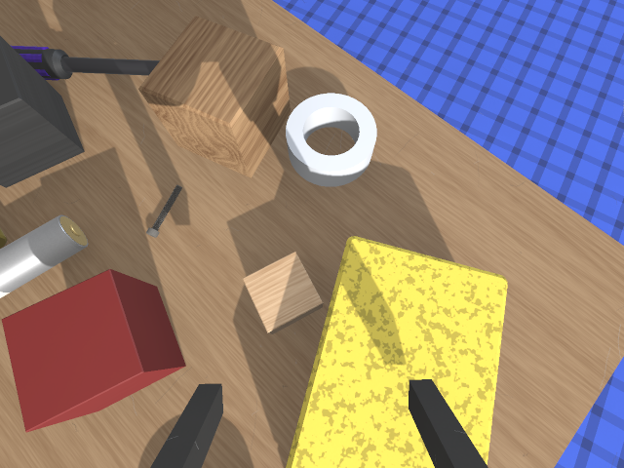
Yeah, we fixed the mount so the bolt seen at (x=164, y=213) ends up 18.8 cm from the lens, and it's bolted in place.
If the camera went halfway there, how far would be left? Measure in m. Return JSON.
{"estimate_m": 0.094}

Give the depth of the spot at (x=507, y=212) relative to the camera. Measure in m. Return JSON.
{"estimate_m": 0.19}

